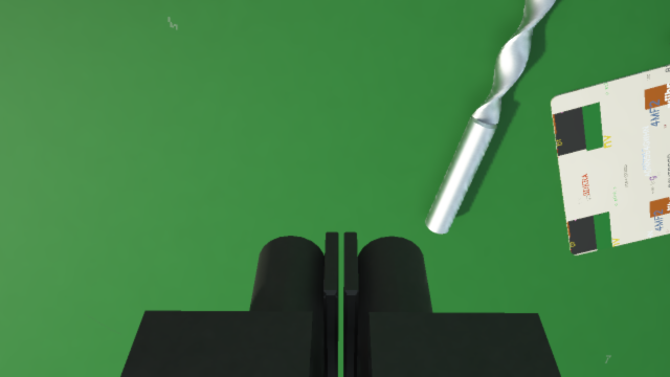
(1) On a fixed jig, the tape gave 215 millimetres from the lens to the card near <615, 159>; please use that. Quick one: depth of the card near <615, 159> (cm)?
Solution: 21.5 centimetres
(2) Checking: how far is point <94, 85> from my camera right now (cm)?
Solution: 19.9 centimetres
